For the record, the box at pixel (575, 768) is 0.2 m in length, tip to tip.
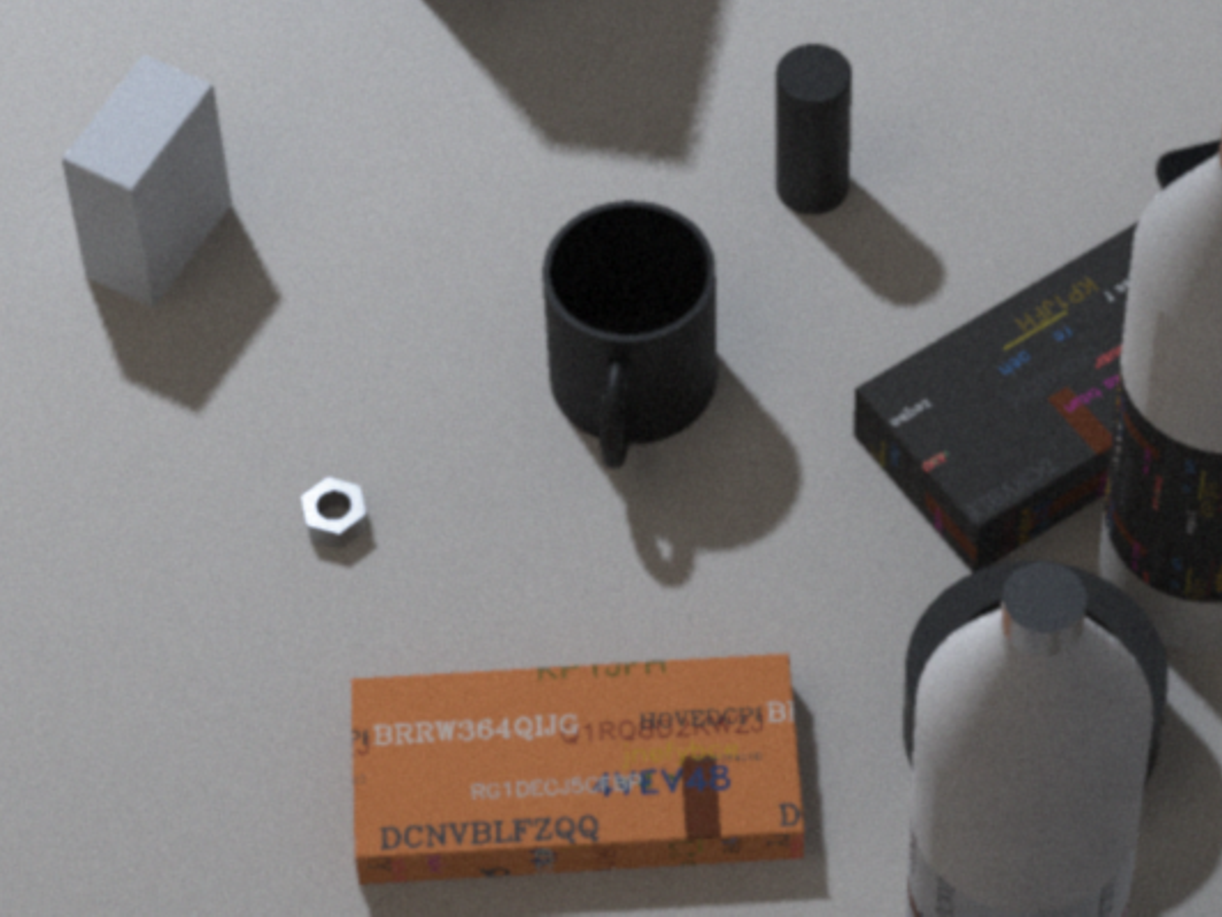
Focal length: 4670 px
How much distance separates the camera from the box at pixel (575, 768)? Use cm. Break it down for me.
Real span: about 20.0 cm (as stated)
Endpoints: (354, 781), (795, 755)
Span in pixels = sqrt((795 - 354)^2 + (781 - 755)^2) = 442 px
Depth = focal length * real span / span in pixels = 4670 * 20.0 / 442 = 211.3 cm
